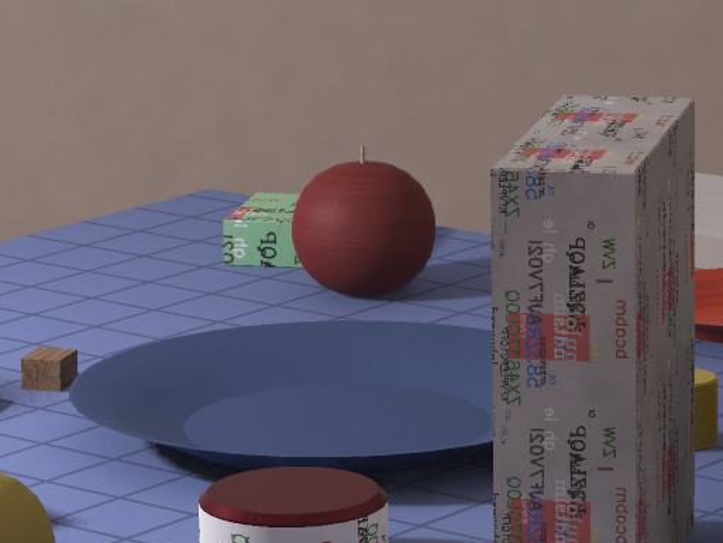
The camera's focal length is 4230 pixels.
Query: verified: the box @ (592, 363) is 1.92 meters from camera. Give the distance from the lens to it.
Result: 1.92 meters
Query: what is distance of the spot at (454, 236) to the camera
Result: 2.77 meters
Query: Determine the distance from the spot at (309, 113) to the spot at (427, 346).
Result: 2.96 meters
